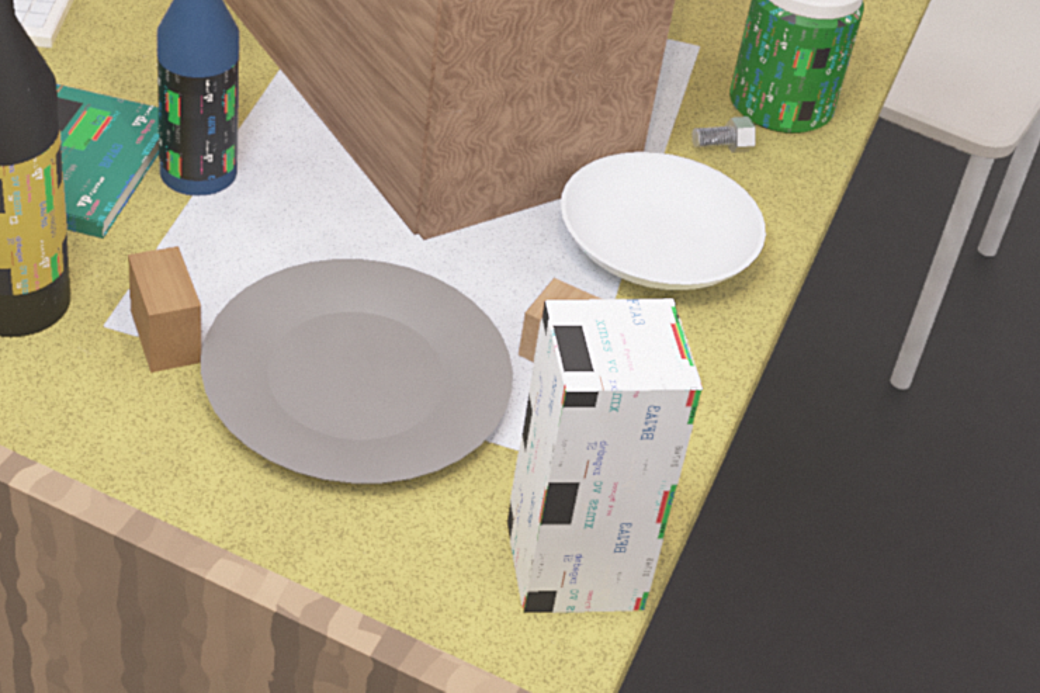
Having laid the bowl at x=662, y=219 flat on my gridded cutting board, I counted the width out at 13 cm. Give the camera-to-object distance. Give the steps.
Physical span = 13.0 cm (given)
Edges: (562, 196), (761, 246)
Span in pixels = sqrt((761 - 562)^2 + (246 - 196)^2) = 205 px
Focal length: about 1670 px
Distance from the camera = focal length * physical span / span in pixels = 1670 * 13.0 / 205 = 105.9 cm
